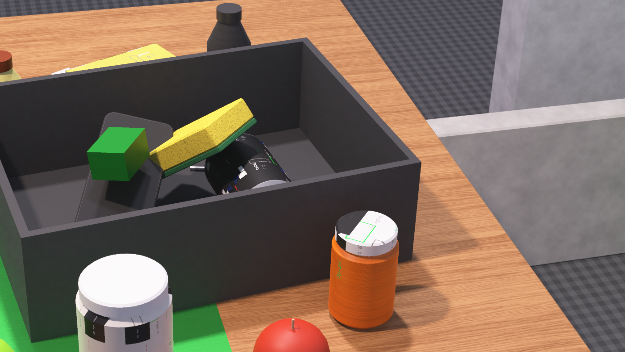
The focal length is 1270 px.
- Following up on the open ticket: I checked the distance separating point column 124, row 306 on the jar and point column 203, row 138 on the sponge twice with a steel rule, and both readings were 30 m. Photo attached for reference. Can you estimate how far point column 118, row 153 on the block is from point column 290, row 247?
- ~19.9 cm
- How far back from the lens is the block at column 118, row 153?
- ~128 cm
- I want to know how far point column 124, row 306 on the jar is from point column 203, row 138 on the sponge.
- It looks closer to 30 cm, so I'd double-check that 30 m.
